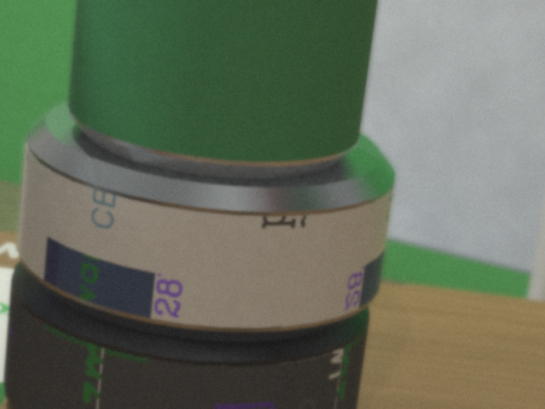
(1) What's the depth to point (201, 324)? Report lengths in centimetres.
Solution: 36.8 centimetres
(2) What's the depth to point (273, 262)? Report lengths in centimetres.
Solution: 36.7 centimetres
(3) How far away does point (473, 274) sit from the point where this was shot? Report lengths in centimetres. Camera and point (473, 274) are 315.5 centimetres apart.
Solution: 315.5 centimetres
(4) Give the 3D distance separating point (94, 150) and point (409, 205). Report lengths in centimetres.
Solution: 136.9 centimetres
